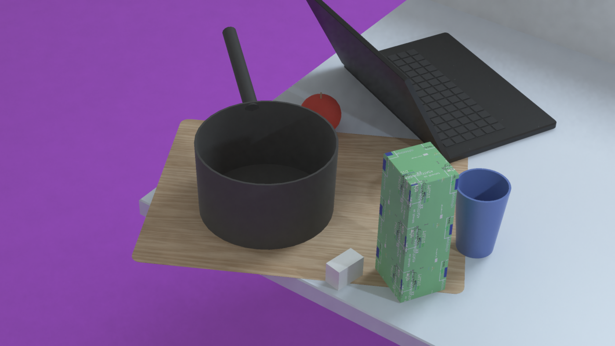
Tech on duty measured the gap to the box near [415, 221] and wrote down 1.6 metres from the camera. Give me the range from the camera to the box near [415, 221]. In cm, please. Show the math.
Depth = 160.0 cm (your figure)
Answer: 160.0 cm
